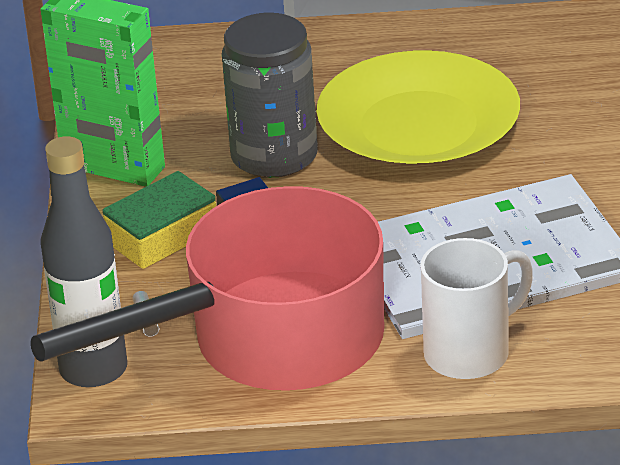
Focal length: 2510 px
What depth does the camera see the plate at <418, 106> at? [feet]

8.1ft.

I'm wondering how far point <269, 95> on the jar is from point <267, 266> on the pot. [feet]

0.6ft.

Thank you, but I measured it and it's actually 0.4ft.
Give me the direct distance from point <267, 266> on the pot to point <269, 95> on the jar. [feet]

0.4ft.

